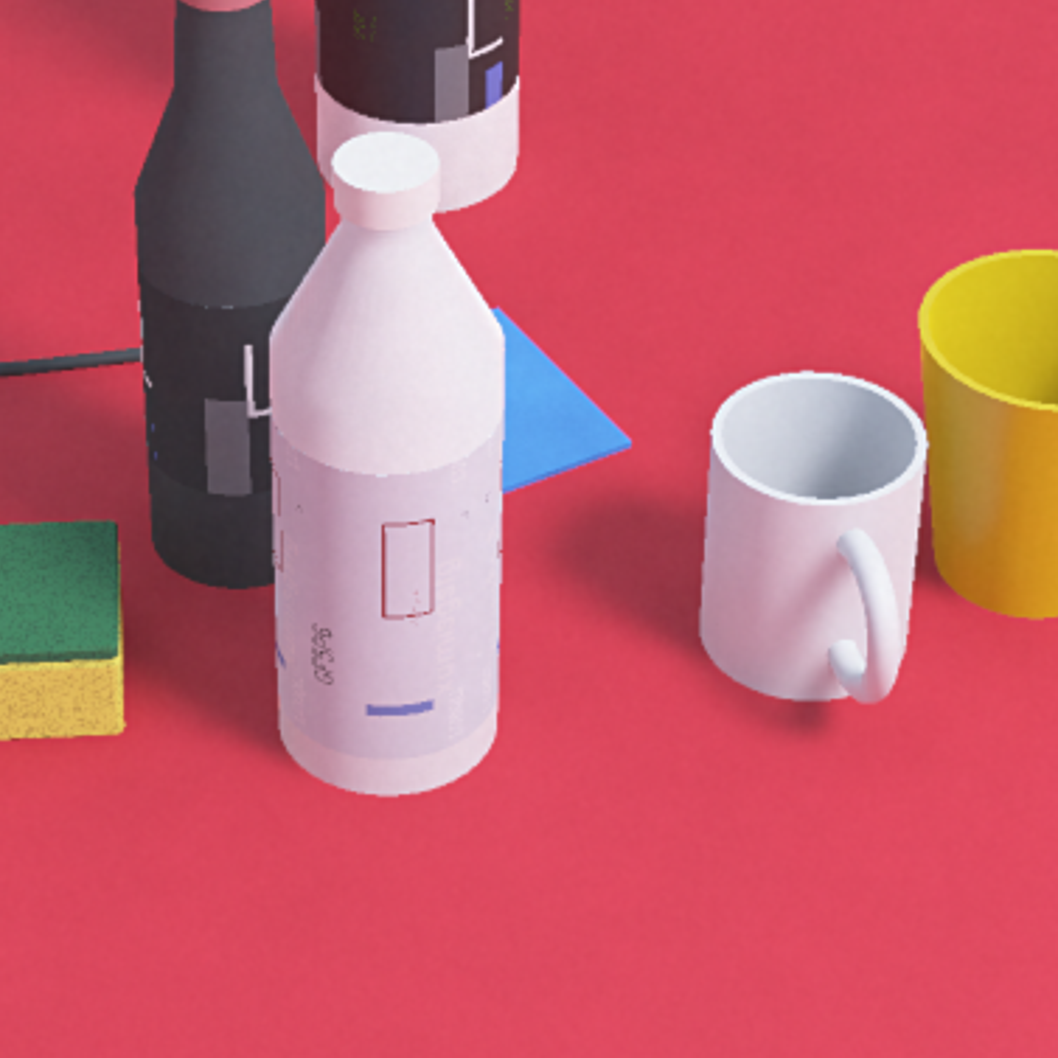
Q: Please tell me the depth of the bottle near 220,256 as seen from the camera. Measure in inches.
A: ~46.9 in
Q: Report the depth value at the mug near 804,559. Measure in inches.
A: ~47 in
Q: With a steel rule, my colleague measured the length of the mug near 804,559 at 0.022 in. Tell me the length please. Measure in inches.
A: It looks closer to 4.1 in, so I'd double-check that 0.022 in.
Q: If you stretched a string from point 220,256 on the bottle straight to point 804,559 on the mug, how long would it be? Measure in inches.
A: ~8 in
